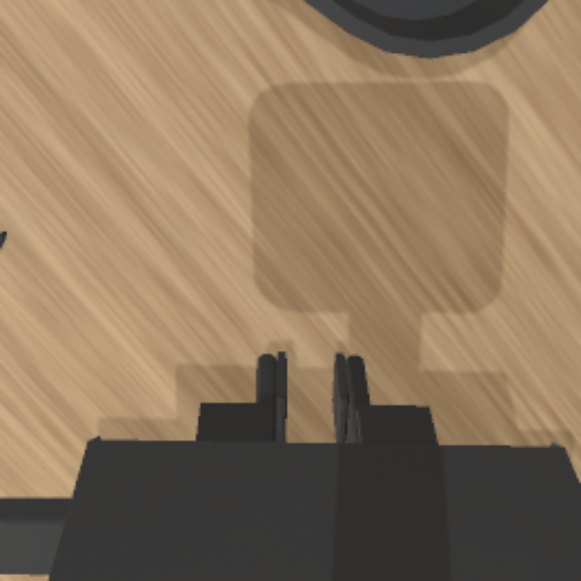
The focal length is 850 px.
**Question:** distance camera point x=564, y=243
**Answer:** Its depth is about 20.1cm.

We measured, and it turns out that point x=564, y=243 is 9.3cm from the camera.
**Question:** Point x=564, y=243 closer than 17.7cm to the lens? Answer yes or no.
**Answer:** yes

